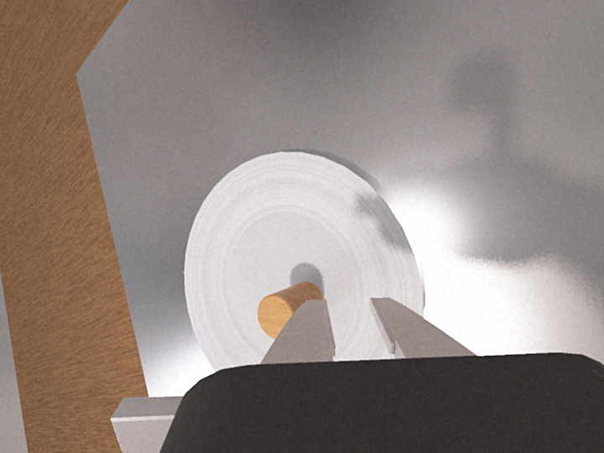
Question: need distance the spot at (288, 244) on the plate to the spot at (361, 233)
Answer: 78 mm

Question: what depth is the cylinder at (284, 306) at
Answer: 215 mm

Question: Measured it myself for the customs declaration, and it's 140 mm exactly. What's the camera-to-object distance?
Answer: 140 mm

